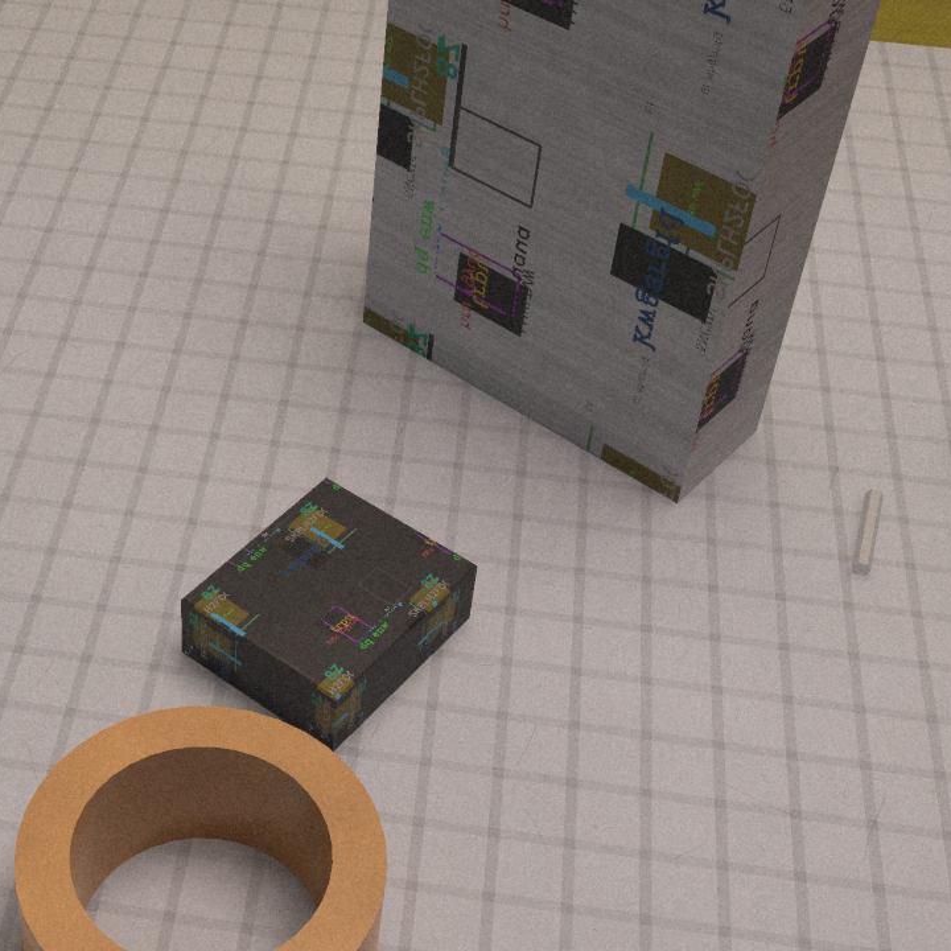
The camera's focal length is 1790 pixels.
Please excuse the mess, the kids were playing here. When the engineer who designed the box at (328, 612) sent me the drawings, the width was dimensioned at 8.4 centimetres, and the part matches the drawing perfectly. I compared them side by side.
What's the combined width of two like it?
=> It works out to 16.8 centimetres.
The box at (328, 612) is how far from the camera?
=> The depth is 60.8 centimetres.
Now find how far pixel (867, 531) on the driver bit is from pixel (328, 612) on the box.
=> Straight line: 21.6 centimetres.
